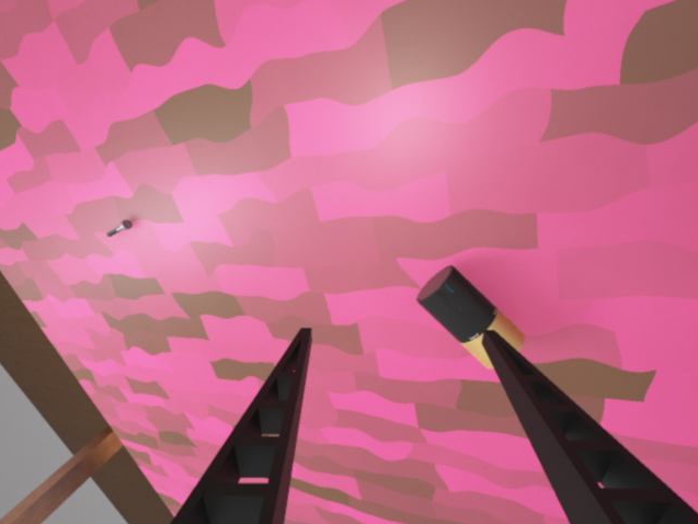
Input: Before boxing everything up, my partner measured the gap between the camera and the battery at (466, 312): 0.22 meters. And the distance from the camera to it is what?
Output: 0.22 meters.
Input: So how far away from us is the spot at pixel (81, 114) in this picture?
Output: Around 0.322 meters.
